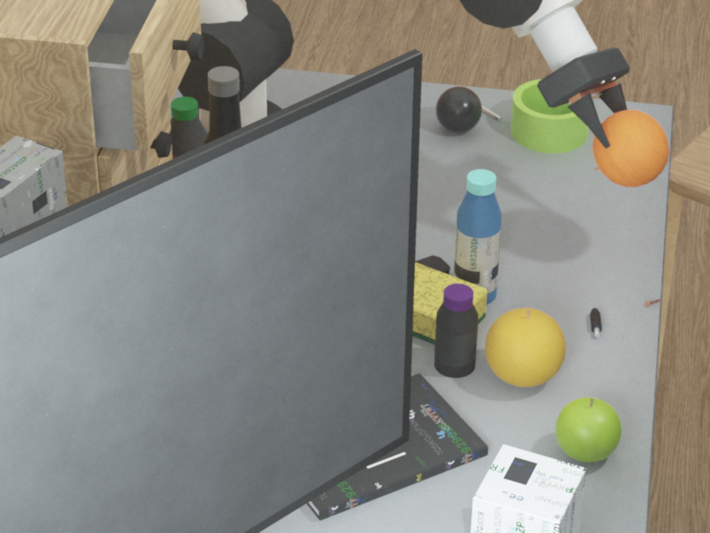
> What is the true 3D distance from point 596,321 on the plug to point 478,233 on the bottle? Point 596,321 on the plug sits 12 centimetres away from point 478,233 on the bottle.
12 centimetres
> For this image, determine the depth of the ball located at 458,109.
171 centimetres
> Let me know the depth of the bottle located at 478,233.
148 centimetres
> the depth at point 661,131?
149 centimetres
